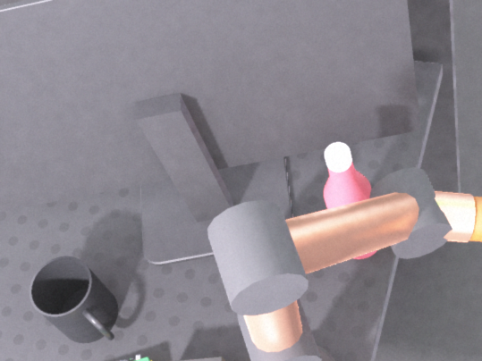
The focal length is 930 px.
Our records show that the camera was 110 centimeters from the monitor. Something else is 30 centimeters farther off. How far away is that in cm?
140
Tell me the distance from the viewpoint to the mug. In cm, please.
128
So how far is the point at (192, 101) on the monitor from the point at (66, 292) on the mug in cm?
36
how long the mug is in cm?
13
